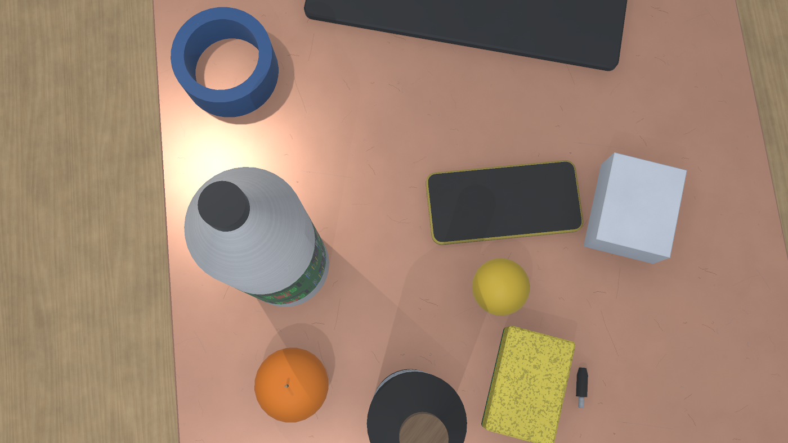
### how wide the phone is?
It's about 0.076 m across.

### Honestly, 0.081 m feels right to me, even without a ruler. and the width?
0.076 m

